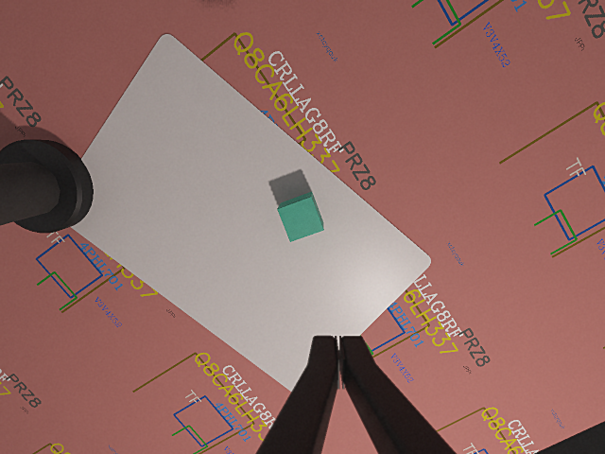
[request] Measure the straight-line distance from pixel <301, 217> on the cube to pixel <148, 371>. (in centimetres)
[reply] Somewhere around 26.1 centimeters.
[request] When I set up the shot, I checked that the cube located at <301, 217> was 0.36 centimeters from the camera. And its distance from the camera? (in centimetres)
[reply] About 31.3 centimeters, going by the photo. Is 0.36 centimeters a typo?
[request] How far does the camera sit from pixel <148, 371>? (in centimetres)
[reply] Close to 40 centimeters.
